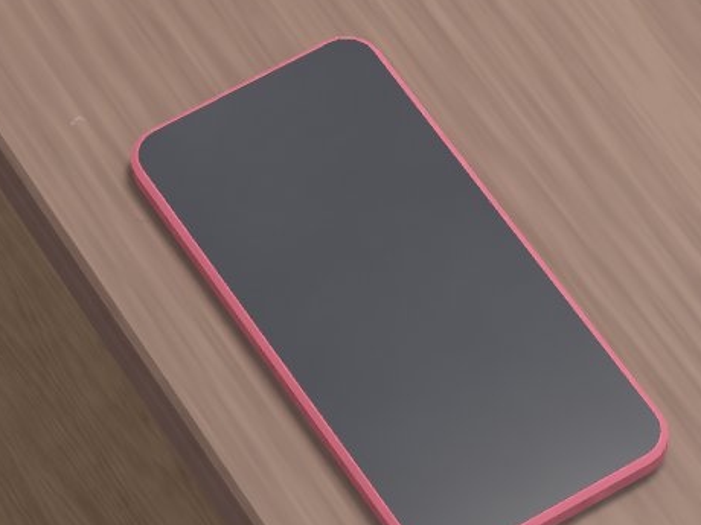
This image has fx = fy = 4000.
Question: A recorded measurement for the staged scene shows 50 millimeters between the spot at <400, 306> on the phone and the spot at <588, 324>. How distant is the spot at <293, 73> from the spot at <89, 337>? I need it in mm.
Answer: Straight line: 898 millimeters.

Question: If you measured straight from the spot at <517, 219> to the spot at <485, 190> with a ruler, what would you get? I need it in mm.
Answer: Straight line: 12 millimeters.

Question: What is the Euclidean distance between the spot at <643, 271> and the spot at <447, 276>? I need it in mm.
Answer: I get 54 millimeters.

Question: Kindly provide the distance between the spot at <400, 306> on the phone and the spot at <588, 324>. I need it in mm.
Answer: It comes to 50 millimeters.

